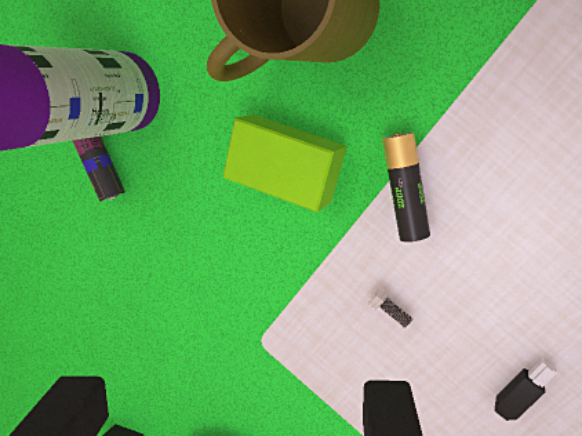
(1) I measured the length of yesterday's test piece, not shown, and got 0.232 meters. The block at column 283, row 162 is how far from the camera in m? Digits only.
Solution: 0.361
